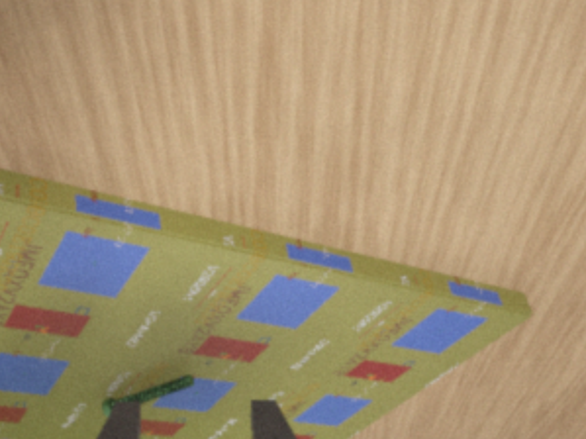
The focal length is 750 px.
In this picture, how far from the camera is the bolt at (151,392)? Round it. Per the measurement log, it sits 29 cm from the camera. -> 29 cm
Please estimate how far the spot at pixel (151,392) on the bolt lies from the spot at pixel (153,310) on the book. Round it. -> approx. 5 cm
